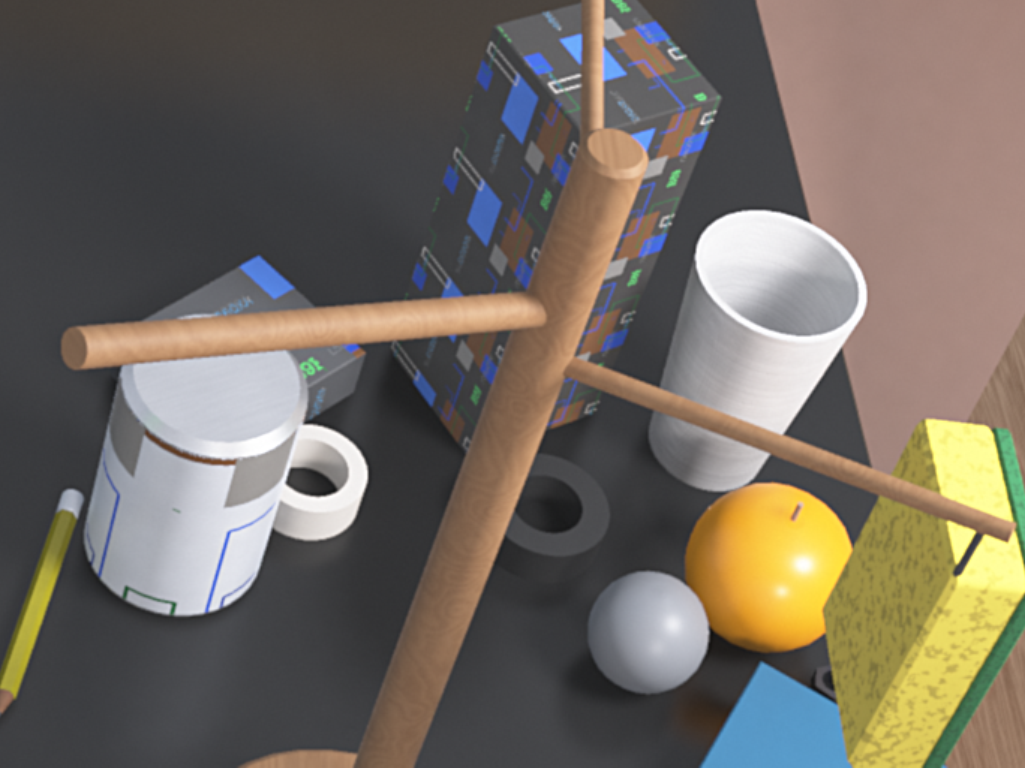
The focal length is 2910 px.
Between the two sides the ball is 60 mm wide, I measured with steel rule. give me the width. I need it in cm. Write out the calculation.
True span = 6.0 cm (from the question)
There's nothing to calculate: the width is 6.0 cm.
